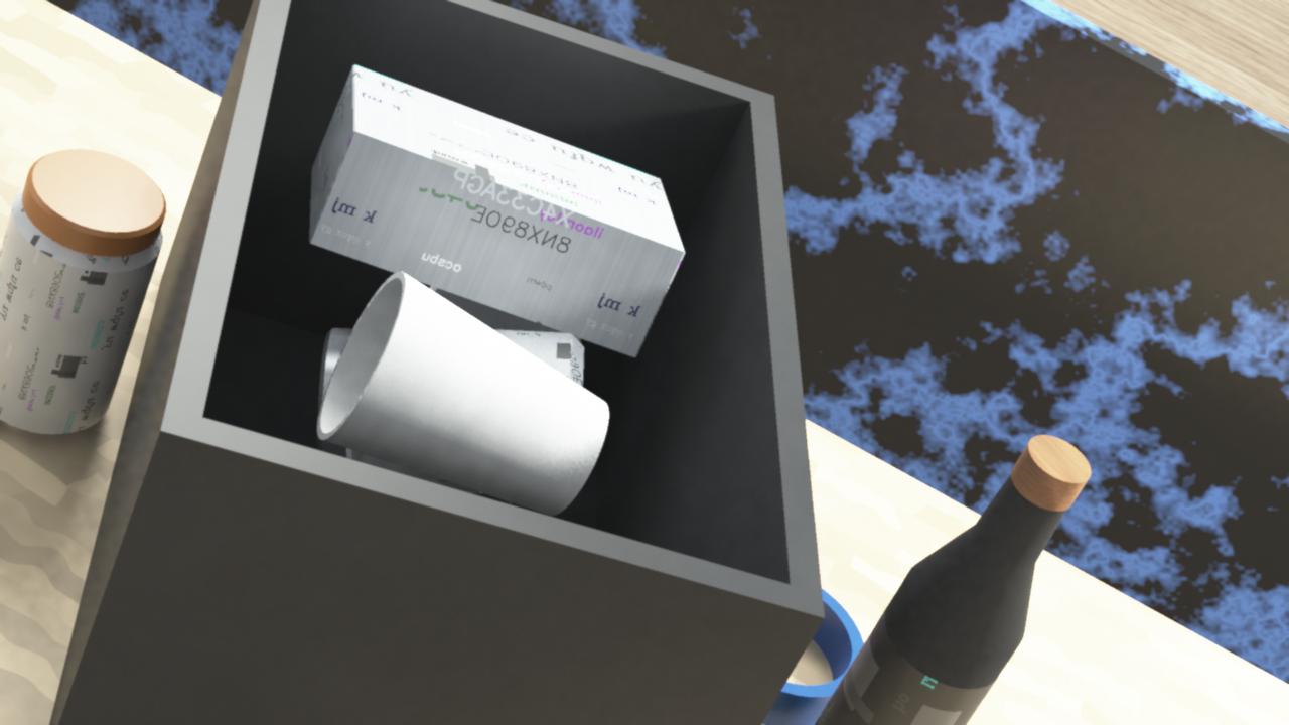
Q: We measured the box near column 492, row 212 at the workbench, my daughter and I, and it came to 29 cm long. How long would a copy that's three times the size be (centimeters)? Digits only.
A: 87
